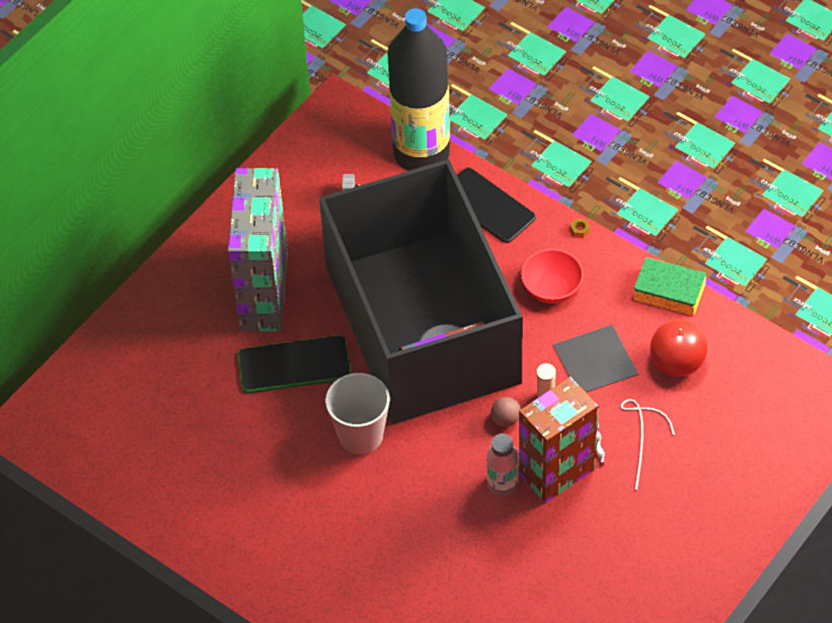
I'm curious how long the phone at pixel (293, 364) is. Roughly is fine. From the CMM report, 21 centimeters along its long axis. The true length of the phone at pixel (293, 364), not its pixel size, is 21 centimeters.
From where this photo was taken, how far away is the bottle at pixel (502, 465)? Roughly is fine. The camera sees the bottle at pixel (502, 465) at a depth of 464 centimeters.
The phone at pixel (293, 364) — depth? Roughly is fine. Measured from the camera, the phone at pixel (293, 364) is 488 centimeters away.
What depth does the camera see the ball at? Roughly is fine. The distance from the camera to the ball is 476 centimeters.
